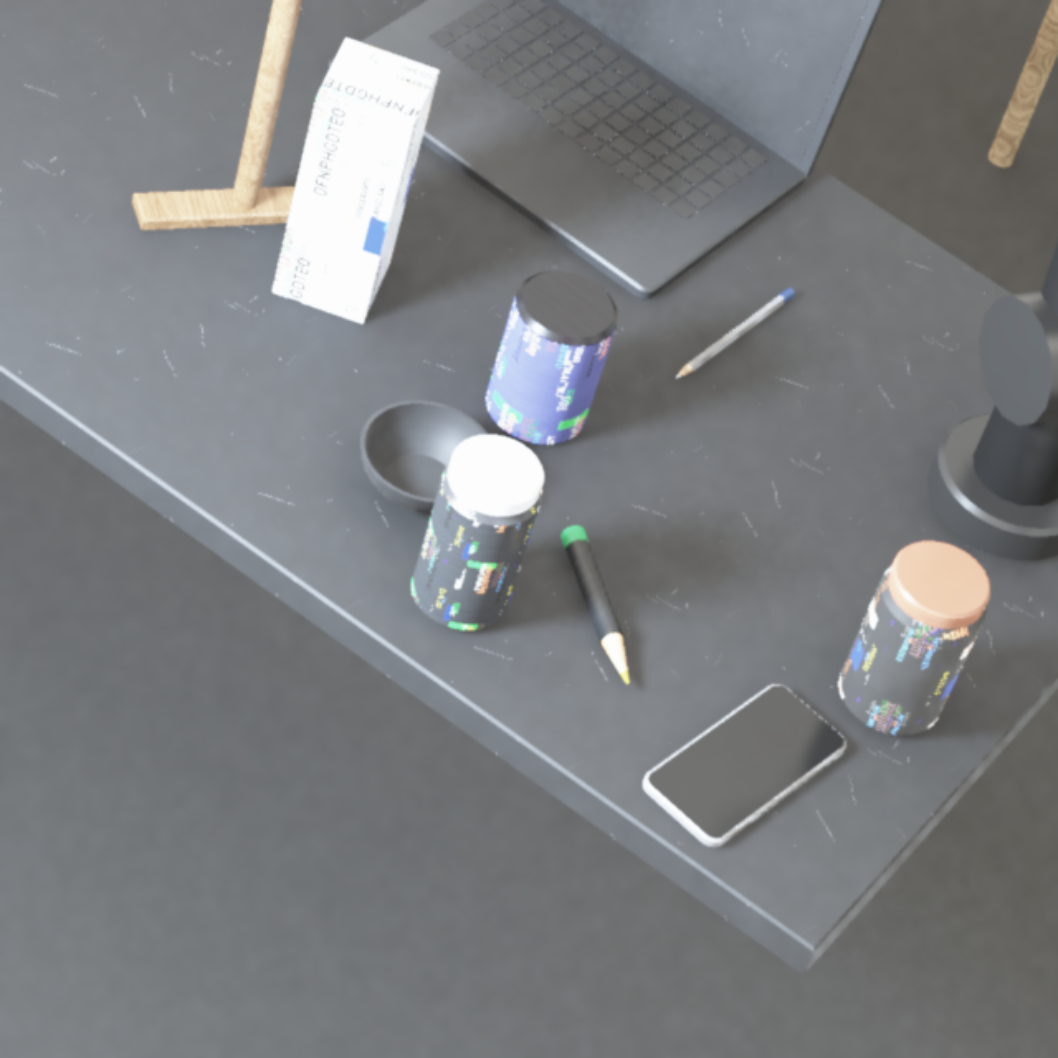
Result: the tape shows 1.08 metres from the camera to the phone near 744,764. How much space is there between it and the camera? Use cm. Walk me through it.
Depth = 108.0 cm (from the question)
There's nothing to calculate: the depth is 108.0 cm.
